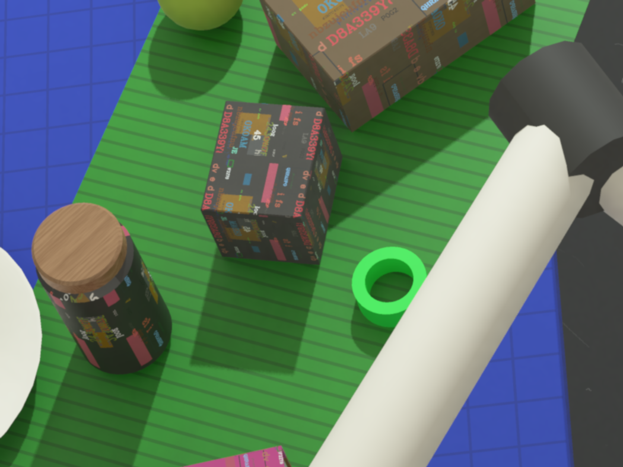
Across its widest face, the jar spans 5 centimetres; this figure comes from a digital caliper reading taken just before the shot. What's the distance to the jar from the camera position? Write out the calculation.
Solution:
Real size = 5.0 cm (your figure)
Edge pixels: (58, 313), (144, 264)
Size in pixels = √((144 - 58)² + (313 - 264)²) = 99 px
Focal length ≈ 3020 px
Distance = focal length · real size / size in pixels = 3020 · 5.0 / 99 = 152.5 cm
